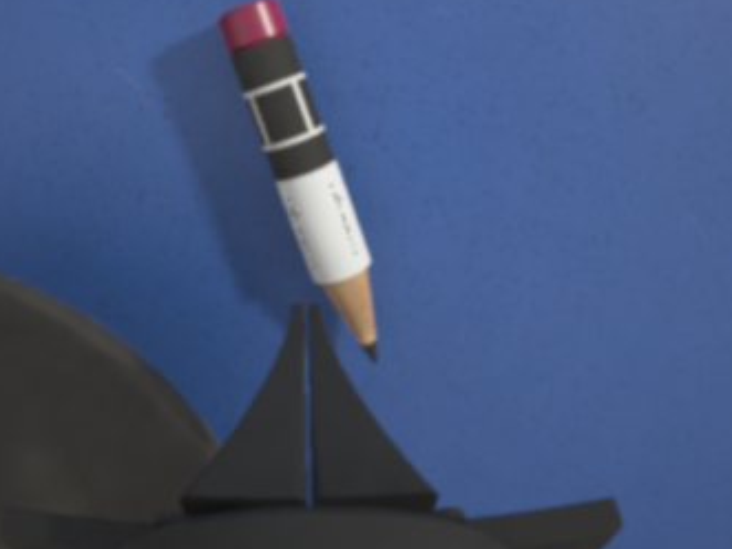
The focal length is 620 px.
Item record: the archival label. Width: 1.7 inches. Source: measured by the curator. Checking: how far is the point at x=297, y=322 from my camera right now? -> Approximately 4.5 inches.
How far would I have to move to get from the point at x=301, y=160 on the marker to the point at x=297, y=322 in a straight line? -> Approximately 1.9 inches.
